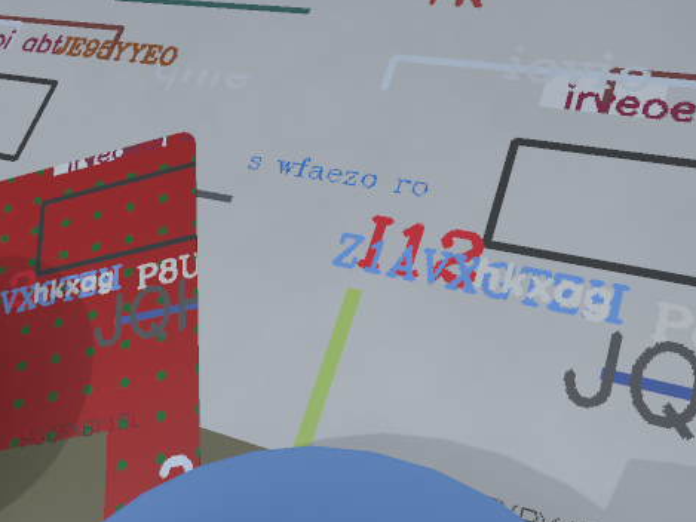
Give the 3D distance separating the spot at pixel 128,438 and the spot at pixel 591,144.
8.2 inches
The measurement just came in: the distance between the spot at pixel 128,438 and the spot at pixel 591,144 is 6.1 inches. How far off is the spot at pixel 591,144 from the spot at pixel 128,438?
6.1 inches
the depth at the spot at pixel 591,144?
8.1 inches
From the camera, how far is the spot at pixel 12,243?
9.9 inches
